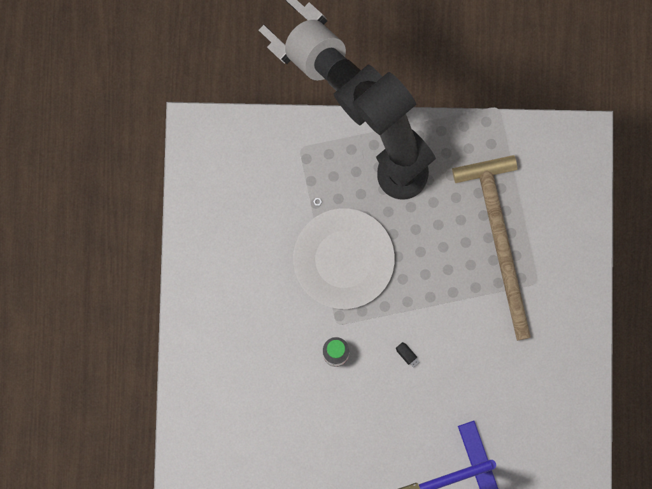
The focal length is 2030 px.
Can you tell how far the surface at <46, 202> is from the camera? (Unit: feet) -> 14.2
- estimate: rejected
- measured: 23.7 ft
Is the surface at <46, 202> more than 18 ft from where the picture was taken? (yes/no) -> yes
